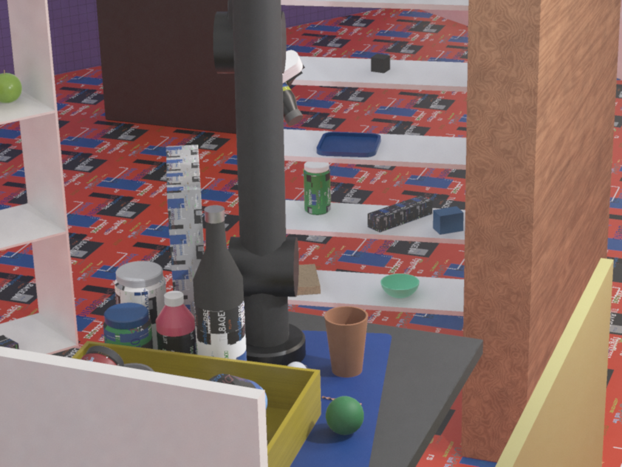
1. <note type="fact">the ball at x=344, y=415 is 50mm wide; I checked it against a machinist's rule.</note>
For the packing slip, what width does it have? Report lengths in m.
0.05m
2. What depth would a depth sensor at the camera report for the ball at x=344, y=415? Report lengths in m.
2.1m
